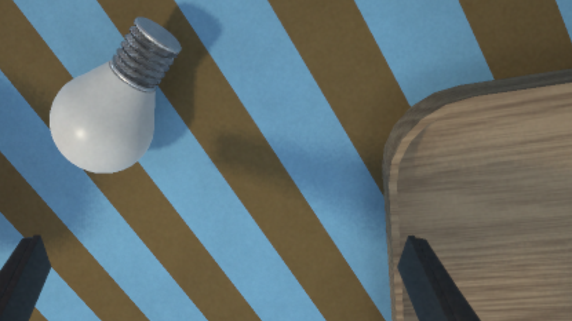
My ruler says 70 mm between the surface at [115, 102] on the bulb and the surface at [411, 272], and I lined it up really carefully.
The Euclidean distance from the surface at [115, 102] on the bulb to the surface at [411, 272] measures 70 mm.
